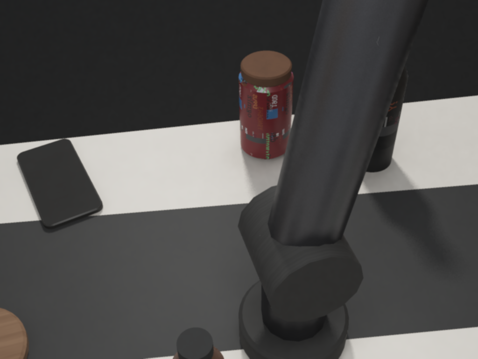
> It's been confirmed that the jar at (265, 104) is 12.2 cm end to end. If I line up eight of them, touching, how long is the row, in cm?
97.6 cm
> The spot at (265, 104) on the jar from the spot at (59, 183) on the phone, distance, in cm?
24.5 cm
